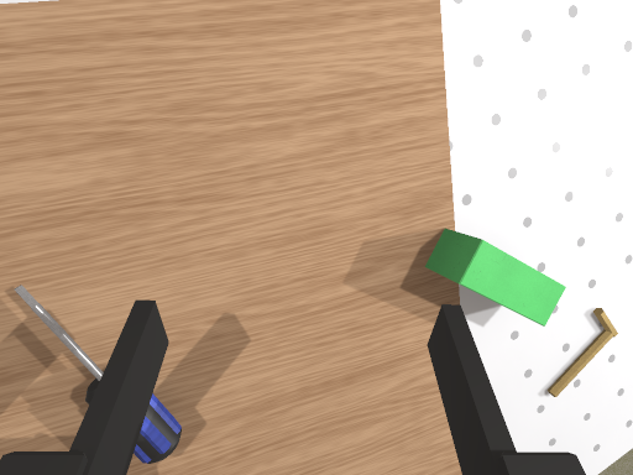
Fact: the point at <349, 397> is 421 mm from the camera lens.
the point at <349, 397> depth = 421 mm
